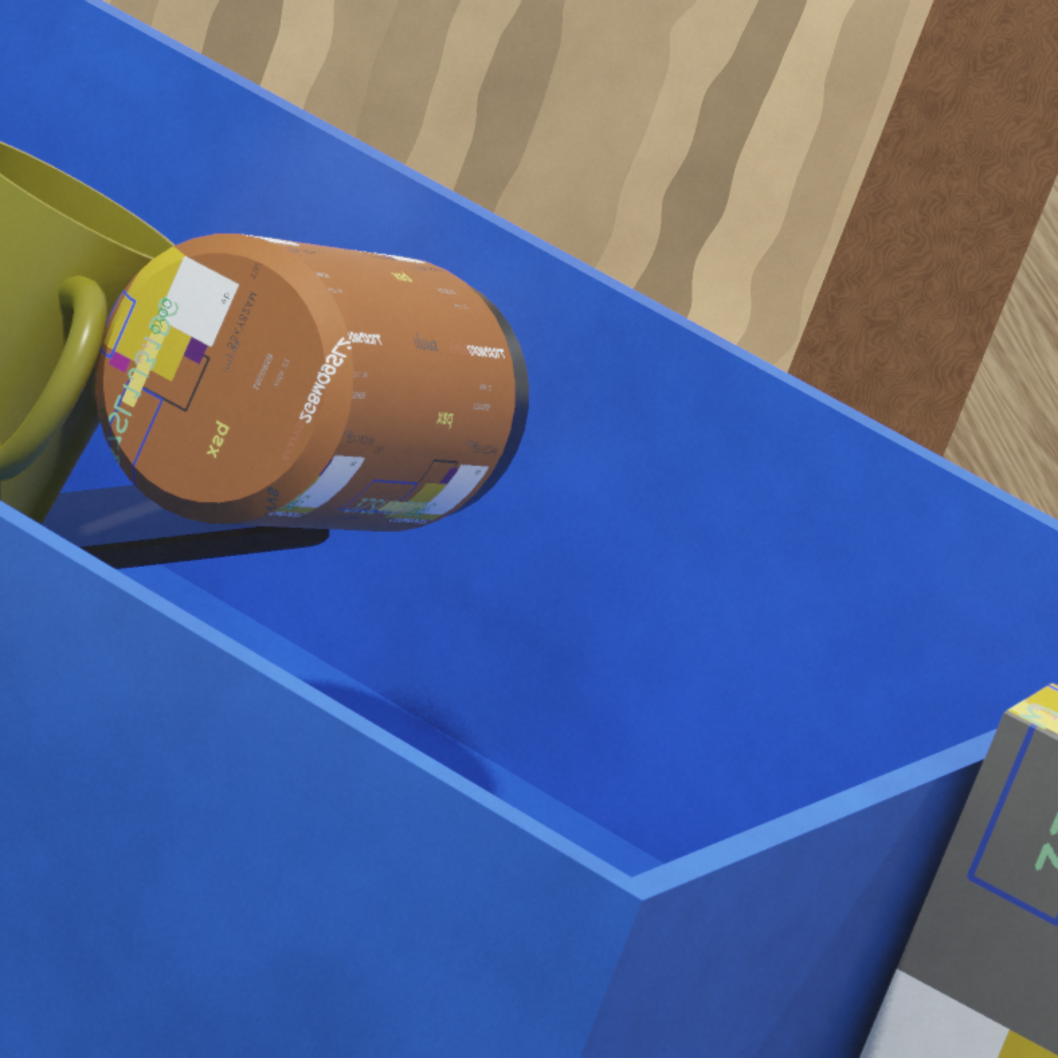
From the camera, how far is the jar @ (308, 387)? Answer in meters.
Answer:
I'd estimate 1.75 metres.
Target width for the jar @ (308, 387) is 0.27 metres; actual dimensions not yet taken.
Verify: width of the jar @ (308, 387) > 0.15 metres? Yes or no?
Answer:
No.
